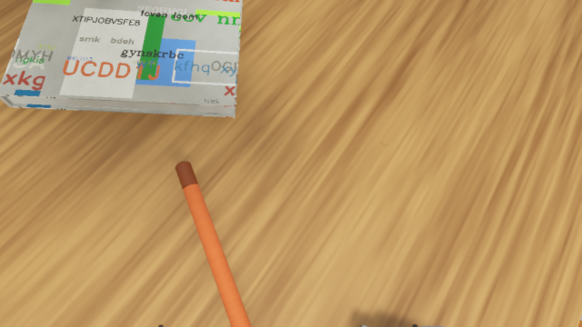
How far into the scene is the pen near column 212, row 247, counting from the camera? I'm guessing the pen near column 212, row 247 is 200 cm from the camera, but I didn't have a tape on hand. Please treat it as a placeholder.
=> Estimated at 17 cm.
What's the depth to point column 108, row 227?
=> Maybe 17.8 cm.
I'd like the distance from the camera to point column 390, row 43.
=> Somewhere near 24.5 cm.
